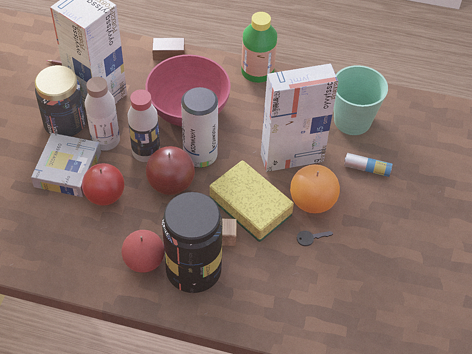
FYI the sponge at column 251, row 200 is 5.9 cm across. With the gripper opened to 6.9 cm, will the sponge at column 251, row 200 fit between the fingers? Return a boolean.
True
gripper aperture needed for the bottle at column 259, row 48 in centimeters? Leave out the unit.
4.3
